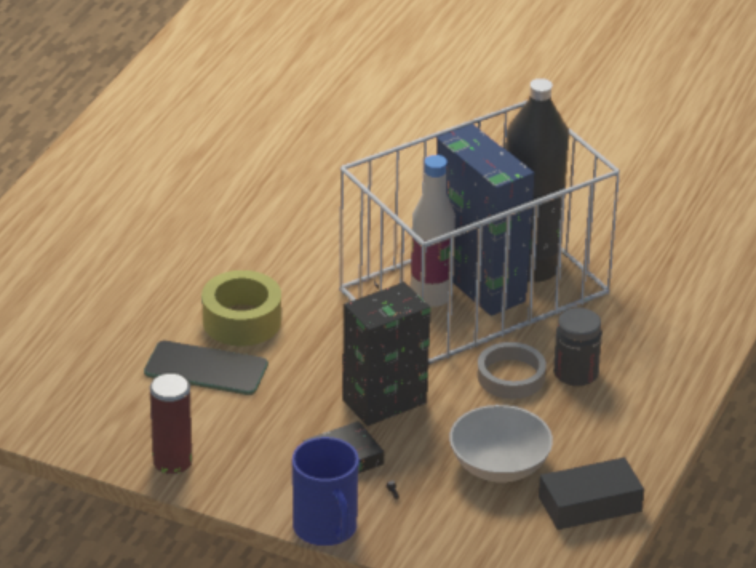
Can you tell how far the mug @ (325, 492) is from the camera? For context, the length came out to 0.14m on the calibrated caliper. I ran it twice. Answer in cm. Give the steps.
Actual size = 14.0 cm (your figure)
Edges: (325, 437), (325, 544)
Size in the image = 544 - 437 = 107 px
Focal length ≈ 2870 px
Distance = focal length × actual size / size in the image = 2870 × 14.0 / 107 = 375.5 cm
